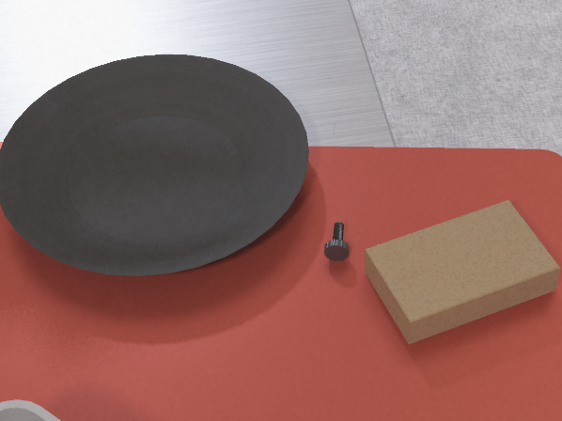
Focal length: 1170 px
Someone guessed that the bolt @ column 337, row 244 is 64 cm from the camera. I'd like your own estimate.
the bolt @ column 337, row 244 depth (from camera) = 66.7 cm
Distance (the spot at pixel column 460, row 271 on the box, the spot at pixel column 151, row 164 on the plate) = 20.9 cm
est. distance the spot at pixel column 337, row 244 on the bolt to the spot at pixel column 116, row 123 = 18.2 cm
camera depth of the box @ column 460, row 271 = 64.2 cm
